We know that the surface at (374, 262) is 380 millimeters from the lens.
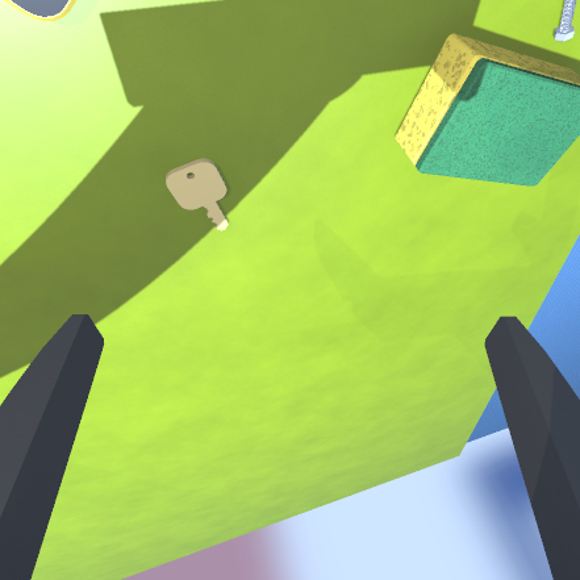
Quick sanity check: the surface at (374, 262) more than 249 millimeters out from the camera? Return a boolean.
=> true
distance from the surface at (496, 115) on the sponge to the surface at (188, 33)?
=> about 169 millimeters
